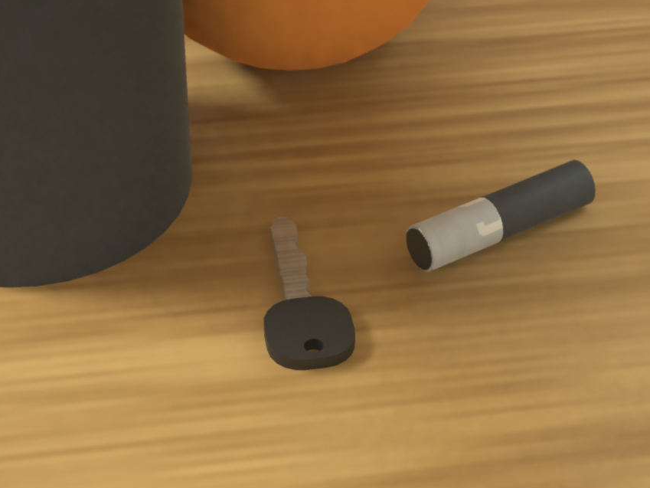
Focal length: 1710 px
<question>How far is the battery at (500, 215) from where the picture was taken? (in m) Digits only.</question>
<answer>0.37</answer>
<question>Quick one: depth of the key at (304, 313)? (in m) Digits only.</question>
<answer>0.35</answer>
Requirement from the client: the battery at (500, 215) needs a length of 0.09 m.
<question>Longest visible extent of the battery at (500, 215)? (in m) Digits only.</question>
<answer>0.05</answer>
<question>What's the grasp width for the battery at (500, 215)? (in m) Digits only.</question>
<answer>0.01</answer>
